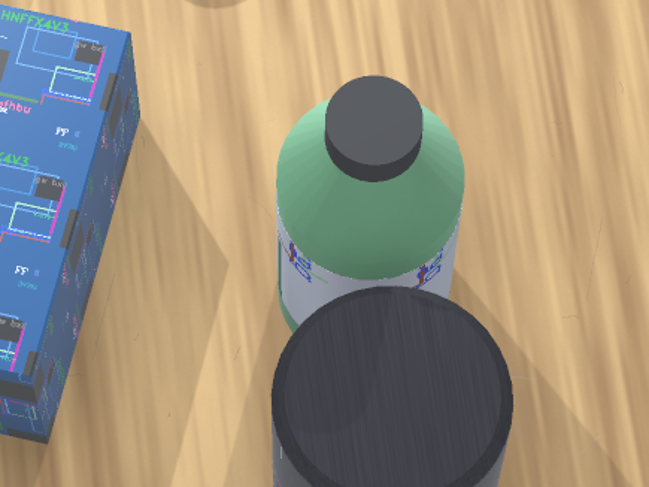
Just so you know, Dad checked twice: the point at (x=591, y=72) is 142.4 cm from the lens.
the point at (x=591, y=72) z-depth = 142.4 cm
